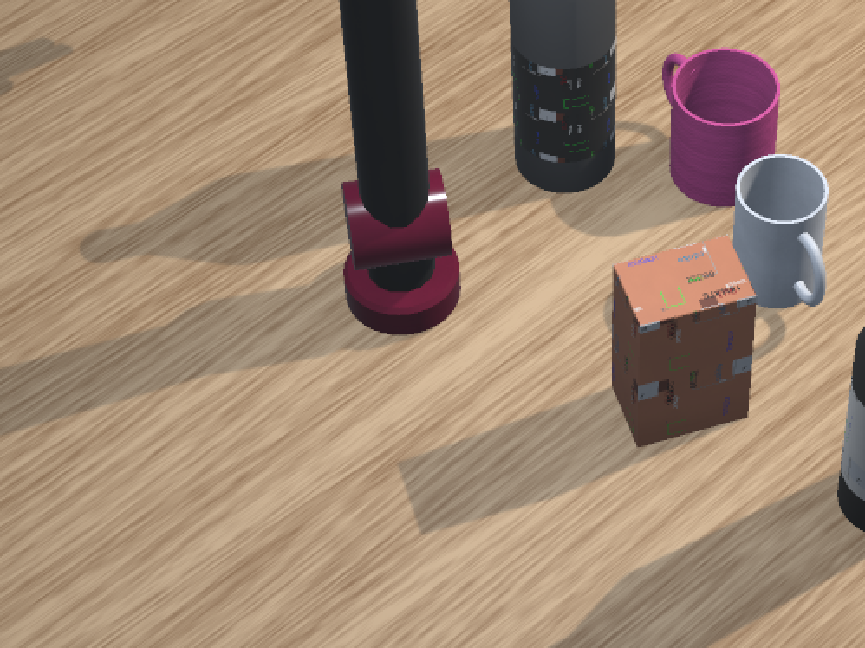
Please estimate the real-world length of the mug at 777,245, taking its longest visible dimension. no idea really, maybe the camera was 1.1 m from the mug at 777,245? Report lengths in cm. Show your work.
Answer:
Distance from the camera ≈ 210.0 cm
Edges: (778, 307), (781, 155)
Size in pixels = √((781 - 778)² + (307 - 155)²) = 152 px
Focal length ≈ 2540 px
Real size = distance from the camera × size in pixels / focal length = 210.0 × 152 / 2540 = 12.6 cm
